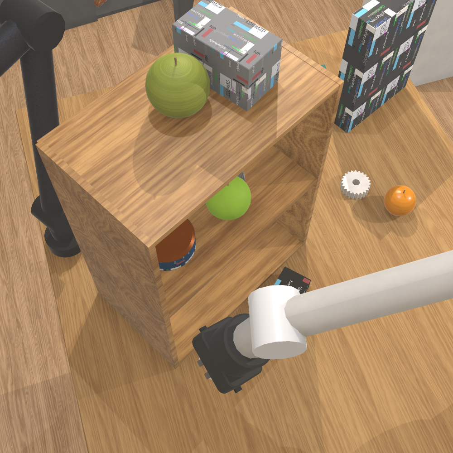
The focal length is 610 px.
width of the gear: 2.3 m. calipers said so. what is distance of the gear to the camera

47.8 inches

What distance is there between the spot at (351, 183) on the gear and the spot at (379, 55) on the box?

9.7 inches

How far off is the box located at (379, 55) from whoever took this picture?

45.1 inches

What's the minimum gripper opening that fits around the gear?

It looks closer to 2.3 inches, so I'd double-check that 2.3 m.

